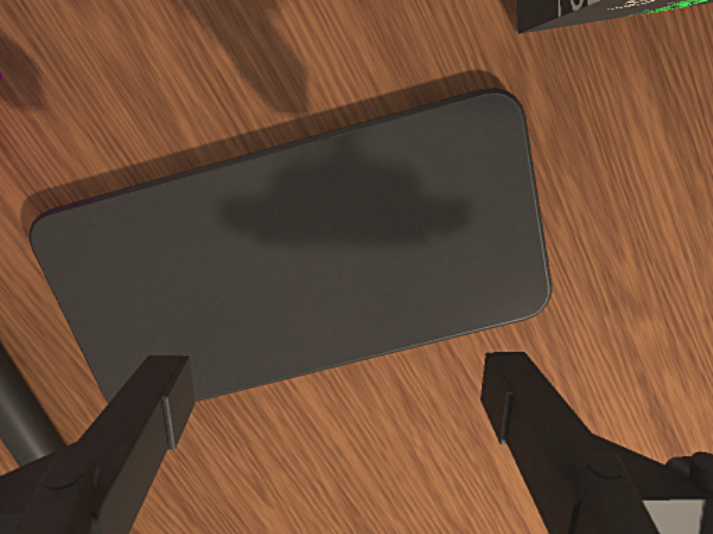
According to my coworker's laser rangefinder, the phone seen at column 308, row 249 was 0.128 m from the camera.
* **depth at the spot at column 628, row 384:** 0.149 m
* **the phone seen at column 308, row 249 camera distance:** 0.128 m
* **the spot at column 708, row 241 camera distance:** 0.136 m
